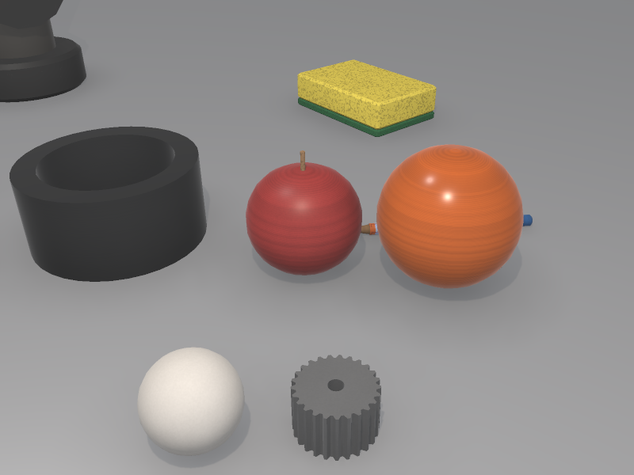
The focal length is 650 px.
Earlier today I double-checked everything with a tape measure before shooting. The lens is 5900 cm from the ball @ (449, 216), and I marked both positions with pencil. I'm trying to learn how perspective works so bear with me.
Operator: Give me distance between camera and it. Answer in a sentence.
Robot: I think there's been a mix-up: it looks like 29 cm, not 5900 cm.
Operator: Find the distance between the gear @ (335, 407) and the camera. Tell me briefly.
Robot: Somewhere near 24 cm.
